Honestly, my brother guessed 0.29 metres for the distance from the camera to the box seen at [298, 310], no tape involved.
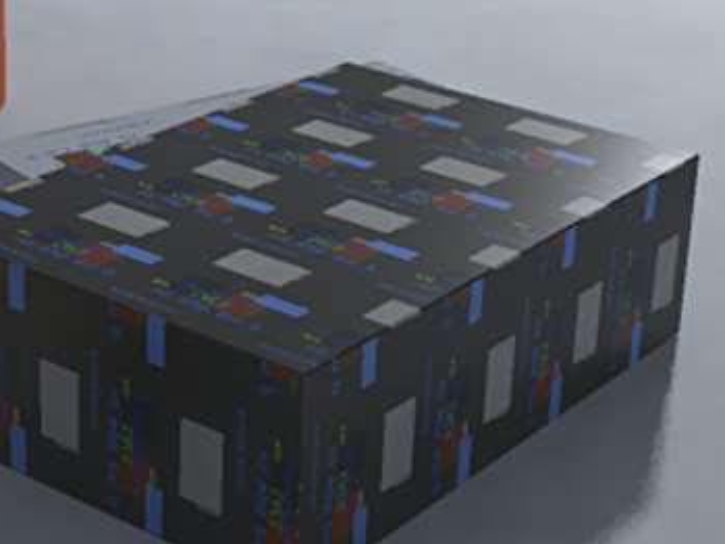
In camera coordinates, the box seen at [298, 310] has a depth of 0.52 metres.
